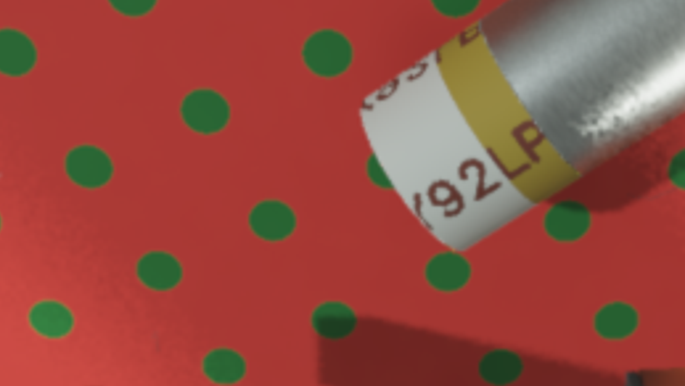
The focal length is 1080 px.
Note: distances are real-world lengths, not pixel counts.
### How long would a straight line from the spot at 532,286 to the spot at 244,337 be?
0.041 m.

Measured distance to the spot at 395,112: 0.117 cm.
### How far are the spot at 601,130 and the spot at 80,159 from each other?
0.068 m.

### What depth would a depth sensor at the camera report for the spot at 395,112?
That 0.117 cm doesn't fit this picture. I'd estimate 0.117 m.

